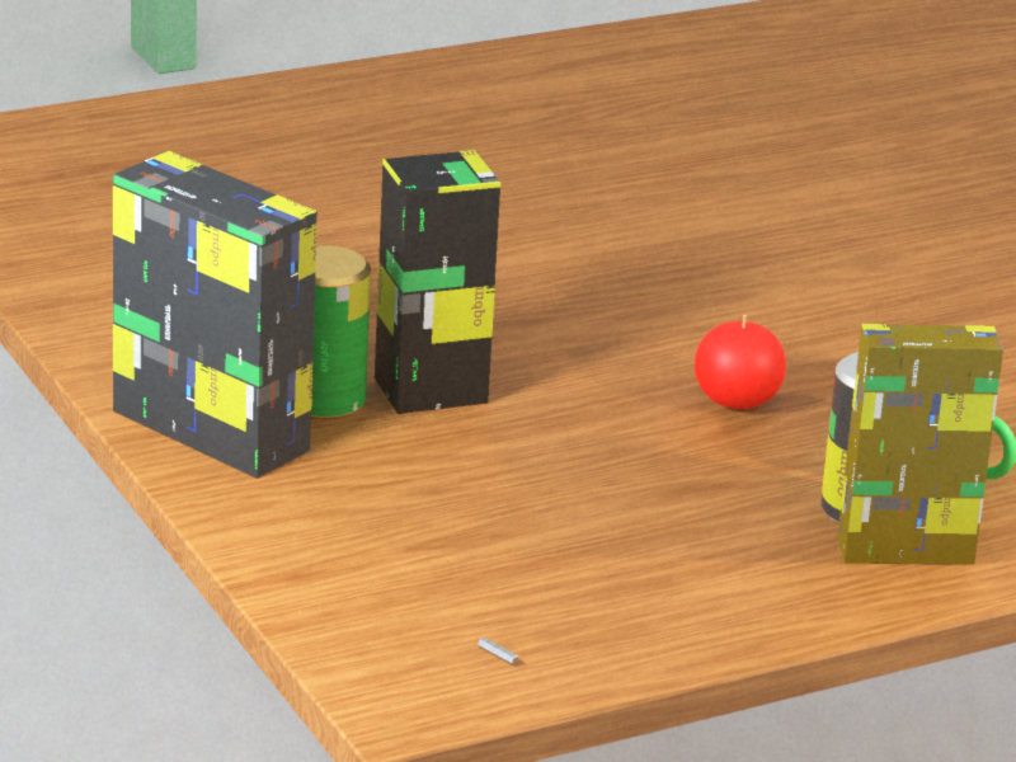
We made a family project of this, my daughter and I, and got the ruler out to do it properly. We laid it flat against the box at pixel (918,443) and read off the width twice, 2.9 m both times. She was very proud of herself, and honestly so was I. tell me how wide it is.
It looks closer to 0.1 m, so I'd double-check that 2.9 m.
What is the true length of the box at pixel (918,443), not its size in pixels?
0.18 m
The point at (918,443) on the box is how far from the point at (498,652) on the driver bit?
0.35 m
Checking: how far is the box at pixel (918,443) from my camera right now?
2.5 m
